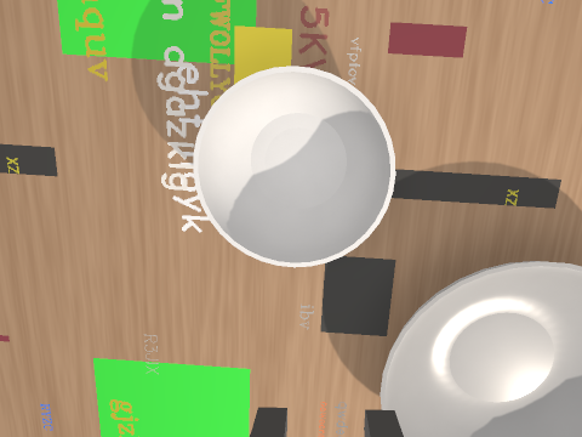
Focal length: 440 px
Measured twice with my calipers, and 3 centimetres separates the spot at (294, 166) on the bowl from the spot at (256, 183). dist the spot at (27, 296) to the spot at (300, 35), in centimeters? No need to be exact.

30

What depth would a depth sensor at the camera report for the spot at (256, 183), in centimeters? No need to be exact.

32

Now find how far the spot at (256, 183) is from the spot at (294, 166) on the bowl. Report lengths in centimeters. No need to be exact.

3

